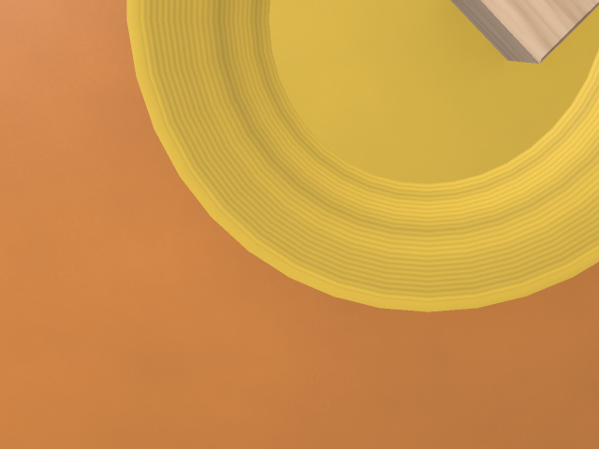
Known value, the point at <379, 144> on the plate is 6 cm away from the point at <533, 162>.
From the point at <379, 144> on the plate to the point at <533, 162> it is 6 cm.
